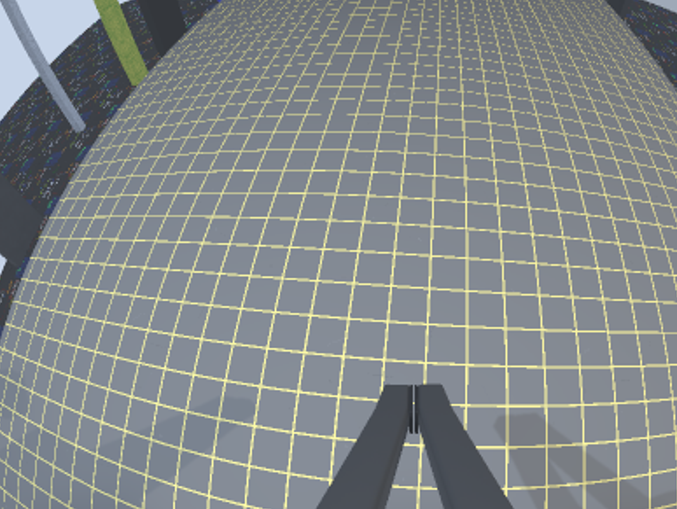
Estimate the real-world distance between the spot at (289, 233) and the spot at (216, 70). 13 inches
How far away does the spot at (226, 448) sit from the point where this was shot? 8.9 inches
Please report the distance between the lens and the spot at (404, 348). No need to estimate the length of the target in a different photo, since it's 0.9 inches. 9.6 inches
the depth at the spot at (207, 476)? 8.6 inches
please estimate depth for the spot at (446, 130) 13.7 inches
